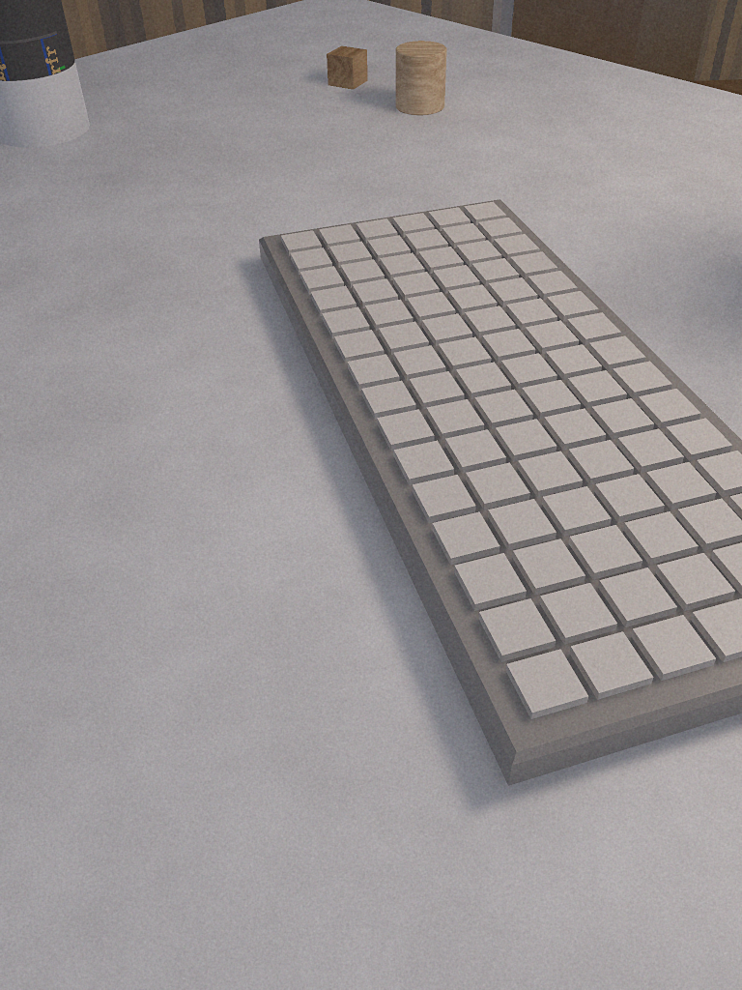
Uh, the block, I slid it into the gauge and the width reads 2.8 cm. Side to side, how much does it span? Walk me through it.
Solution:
True size ≈ 2.8 cm (given)
So the width is 2.8 cm.
